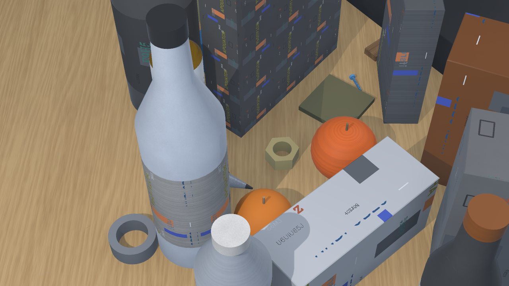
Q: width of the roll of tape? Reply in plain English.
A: Approximately 1.8 in.
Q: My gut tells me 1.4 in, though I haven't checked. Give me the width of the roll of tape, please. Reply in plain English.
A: Something like 1.8 in.
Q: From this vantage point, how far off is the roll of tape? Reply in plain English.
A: I'd say 31.5 in.
